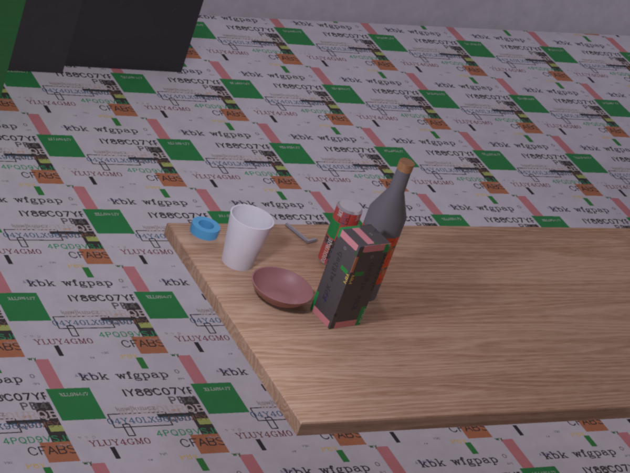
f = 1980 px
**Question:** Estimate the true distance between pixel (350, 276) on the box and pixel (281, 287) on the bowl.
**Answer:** 0.18 metres

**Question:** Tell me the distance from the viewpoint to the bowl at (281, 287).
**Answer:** 3.82 metres

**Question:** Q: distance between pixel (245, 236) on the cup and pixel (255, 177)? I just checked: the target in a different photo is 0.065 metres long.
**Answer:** 2.26 metres

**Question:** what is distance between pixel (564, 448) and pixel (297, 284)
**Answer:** 1.7 metres

